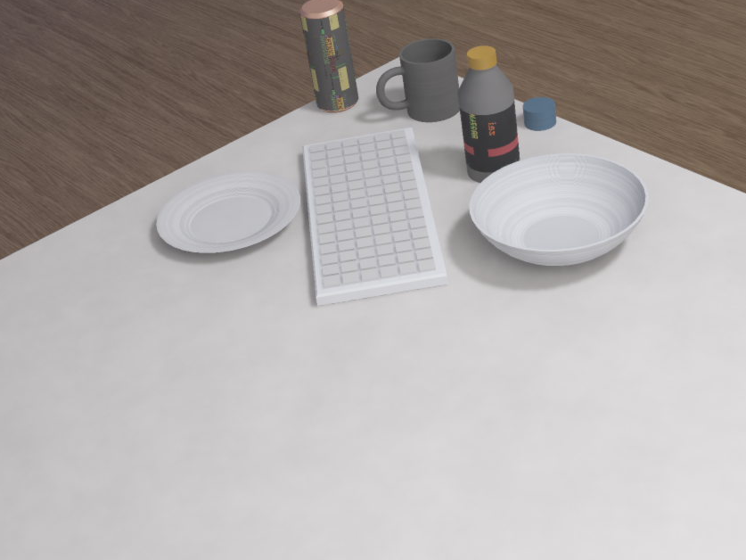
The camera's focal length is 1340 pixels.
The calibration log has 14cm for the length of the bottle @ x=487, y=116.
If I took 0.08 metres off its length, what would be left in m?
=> 0.06
